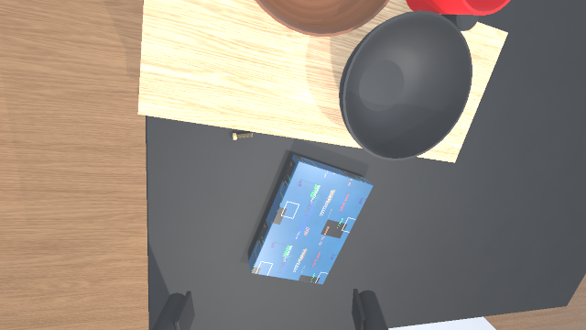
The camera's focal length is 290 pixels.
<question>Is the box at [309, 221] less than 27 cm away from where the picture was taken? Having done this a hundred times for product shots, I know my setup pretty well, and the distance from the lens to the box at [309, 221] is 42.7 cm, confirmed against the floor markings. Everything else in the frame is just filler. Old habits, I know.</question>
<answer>No</answer>
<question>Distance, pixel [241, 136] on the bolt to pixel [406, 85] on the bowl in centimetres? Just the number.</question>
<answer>24.3</answer>
